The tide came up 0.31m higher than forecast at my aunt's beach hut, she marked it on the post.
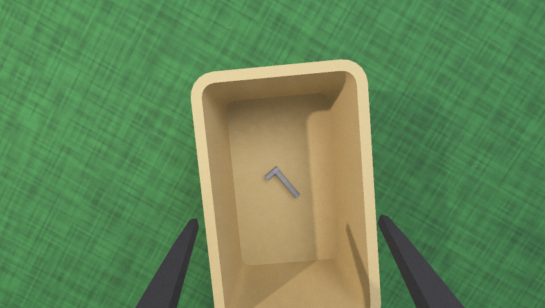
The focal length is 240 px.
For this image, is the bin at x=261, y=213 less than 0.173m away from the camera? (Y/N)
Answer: N
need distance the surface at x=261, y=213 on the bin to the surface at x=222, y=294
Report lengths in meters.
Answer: Roughly 0.091m.
